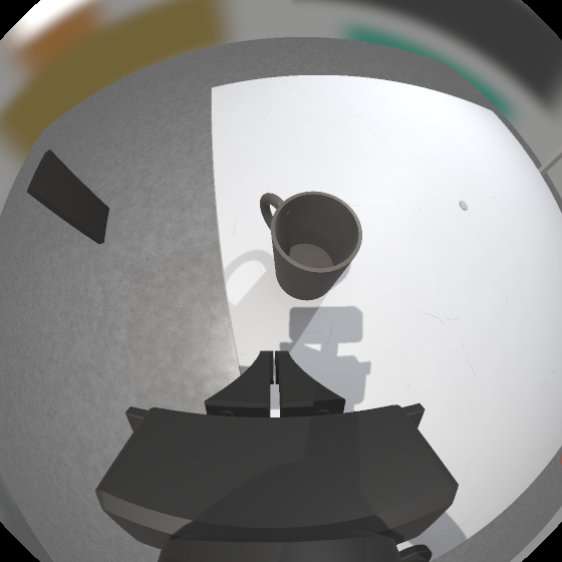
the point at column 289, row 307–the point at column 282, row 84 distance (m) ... 0.483
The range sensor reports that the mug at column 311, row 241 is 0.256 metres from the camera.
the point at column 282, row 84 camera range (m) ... 0.381
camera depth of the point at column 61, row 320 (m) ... 1.109
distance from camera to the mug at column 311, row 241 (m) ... 0.256
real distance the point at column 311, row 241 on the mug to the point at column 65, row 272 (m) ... 1.929
